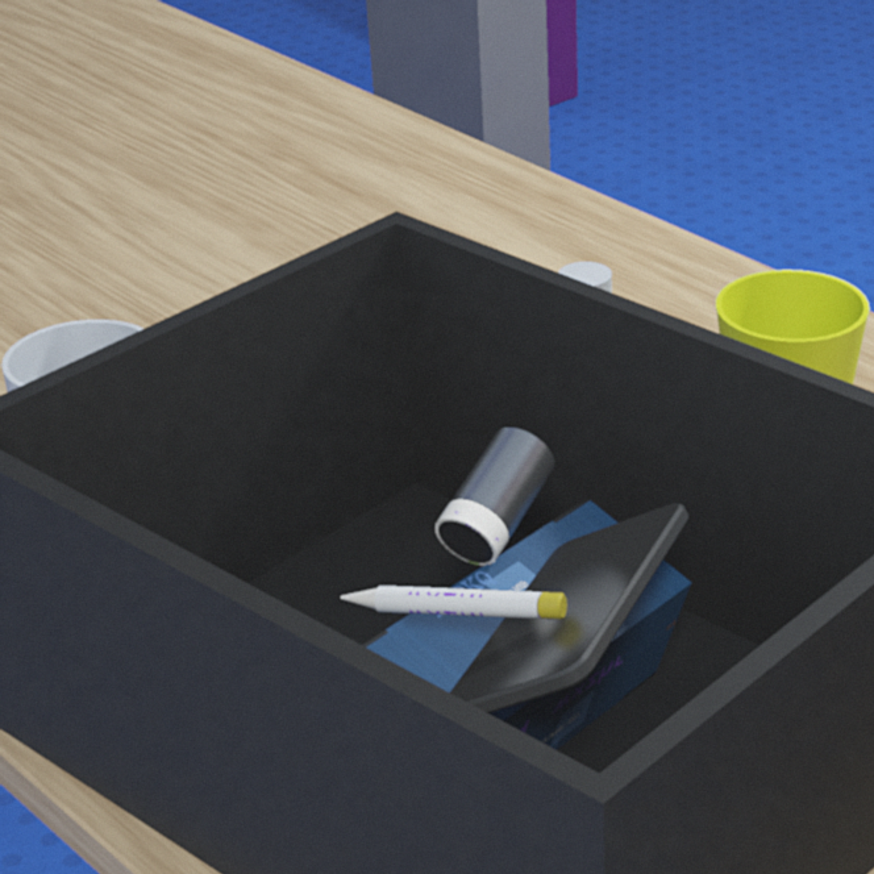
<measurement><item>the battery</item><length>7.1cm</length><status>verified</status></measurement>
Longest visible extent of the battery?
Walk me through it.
Physical size = 7.1 cm (as stated)
Answer: 7.1 cm
